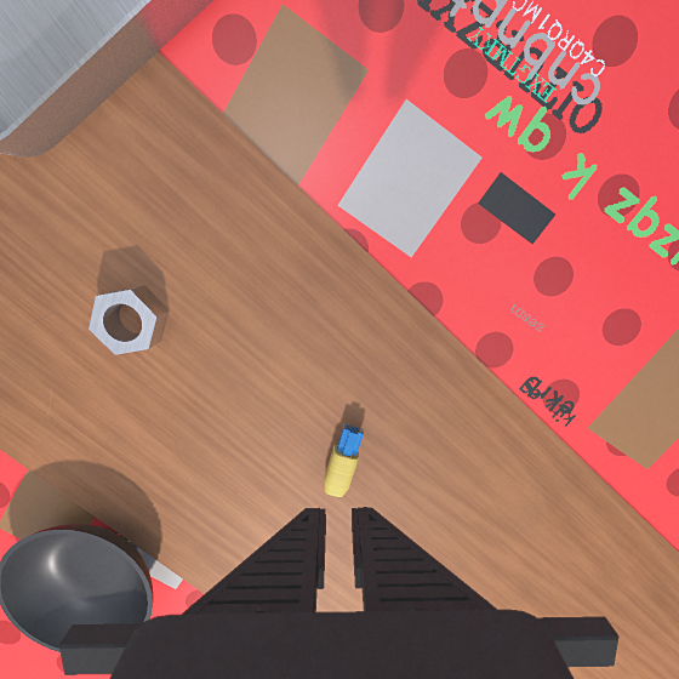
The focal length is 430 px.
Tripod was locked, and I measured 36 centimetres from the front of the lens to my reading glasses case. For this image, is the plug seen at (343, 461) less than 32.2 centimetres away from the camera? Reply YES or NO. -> YES
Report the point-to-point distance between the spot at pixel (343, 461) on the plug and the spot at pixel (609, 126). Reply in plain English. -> Estimated: 22.2 centimetres.
